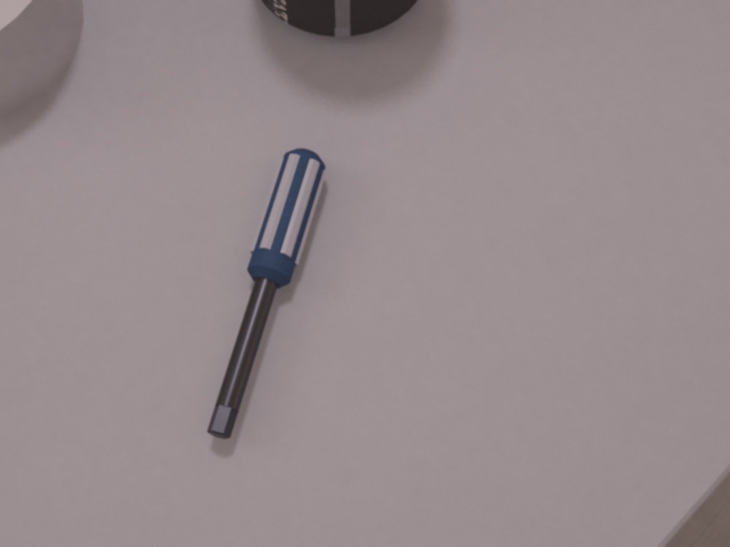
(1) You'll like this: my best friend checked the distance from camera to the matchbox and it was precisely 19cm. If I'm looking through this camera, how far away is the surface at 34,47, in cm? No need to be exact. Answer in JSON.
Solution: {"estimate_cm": 43}
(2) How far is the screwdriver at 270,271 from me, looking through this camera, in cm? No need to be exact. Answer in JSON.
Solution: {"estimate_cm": 40}
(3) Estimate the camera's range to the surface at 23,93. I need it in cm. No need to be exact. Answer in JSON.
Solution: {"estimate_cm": 44}
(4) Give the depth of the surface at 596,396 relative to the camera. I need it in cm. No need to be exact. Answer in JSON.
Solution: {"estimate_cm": 40}
